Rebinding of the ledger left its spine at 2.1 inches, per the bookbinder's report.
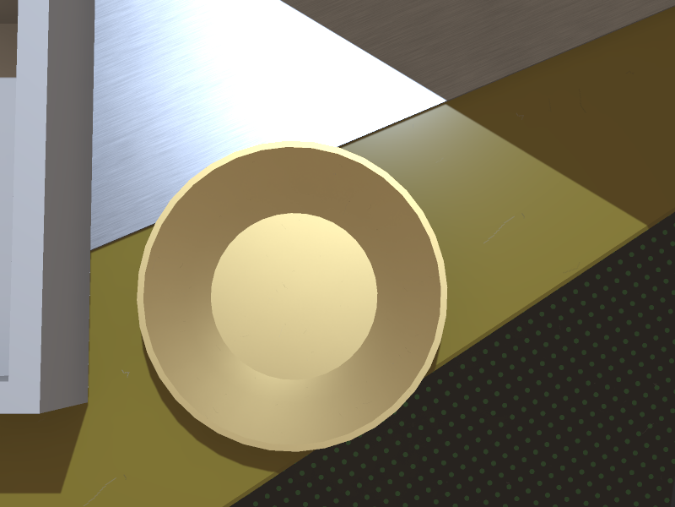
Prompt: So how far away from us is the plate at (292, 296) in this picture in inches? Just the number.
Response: 18.7

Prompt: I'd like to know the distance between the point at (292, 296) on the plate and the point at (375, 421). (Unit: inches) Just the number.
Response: 2.9

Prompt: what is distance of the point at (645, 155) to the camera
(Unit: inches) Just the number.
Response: 19

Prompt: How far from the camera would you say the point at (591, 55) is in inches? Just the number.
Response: 19.2

